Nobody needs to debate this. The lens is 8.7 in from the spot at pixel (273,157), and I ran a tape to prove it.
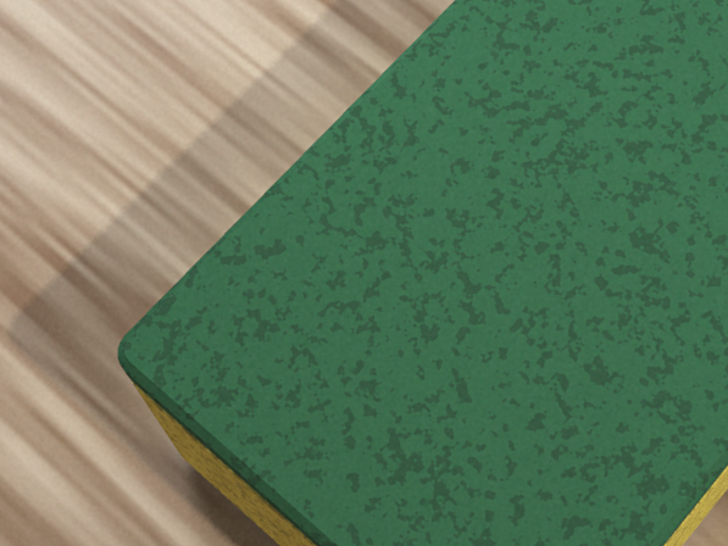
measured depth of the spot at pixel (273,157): 8.7 in
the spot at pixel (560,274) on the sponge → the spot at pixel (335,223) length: 1 in
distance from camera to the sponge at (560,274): 6.7 in
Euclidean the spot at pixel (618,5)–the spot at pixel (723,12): 0.5 in
